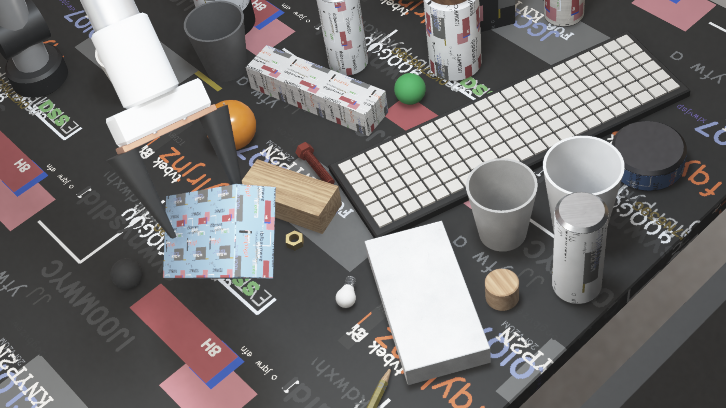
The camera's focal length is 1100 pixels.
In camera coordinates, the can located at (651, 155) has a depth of 126 centimeters.
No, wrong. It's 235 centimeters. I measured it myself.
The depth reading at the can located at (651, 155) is 235 centimeters.
